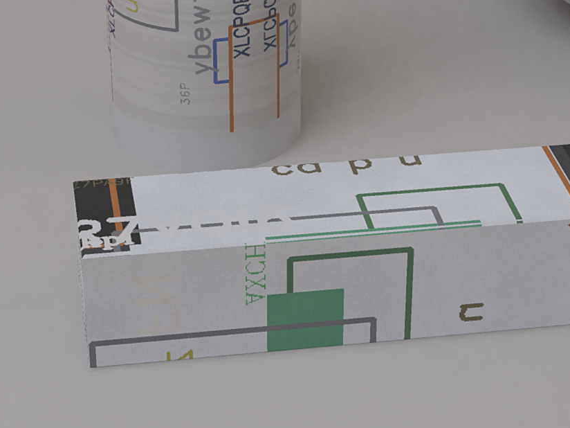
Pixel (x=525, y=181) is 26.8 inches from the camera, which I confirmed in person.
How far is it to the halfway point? 13.4 inches
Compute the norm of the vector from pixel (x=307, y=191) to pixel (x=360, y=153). 5.1 inches
